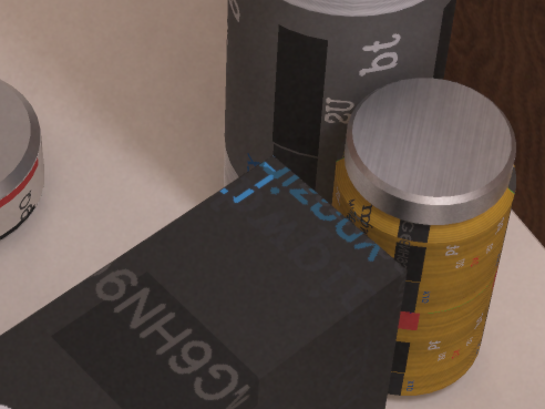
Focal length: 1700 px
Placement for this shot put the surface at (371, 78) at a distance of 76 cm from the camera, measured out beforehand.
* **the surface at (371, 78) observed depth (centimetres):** 76
